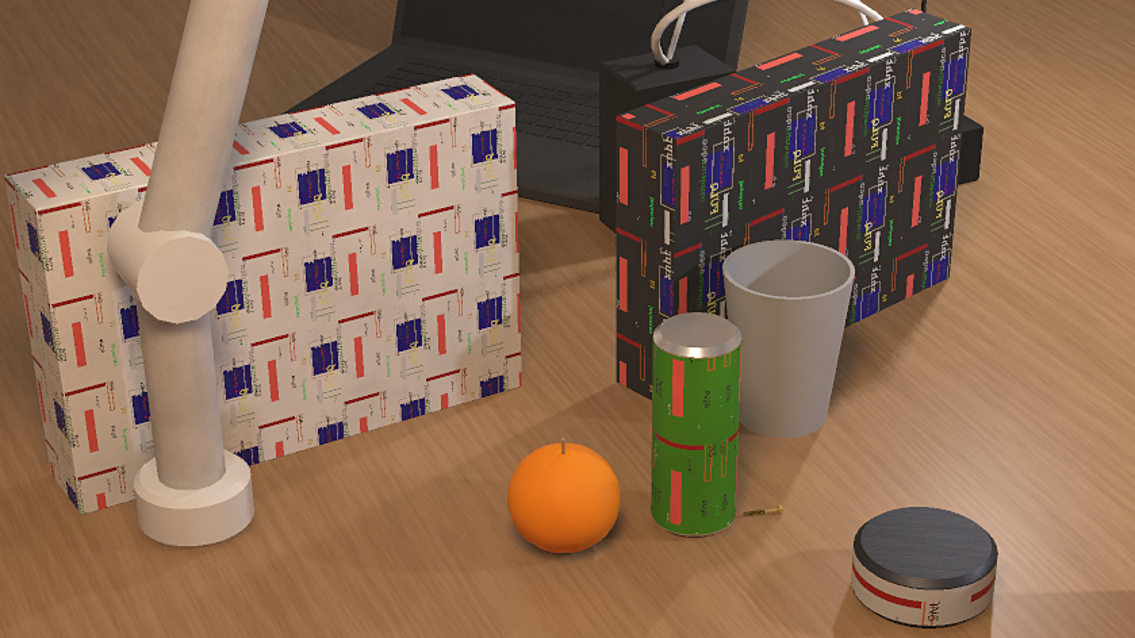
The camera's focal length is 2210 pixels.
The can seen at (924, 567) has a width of 0.08 meters.
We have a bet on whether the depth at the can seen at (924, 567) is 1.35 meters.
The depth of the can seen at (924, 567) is 1.28 meters.
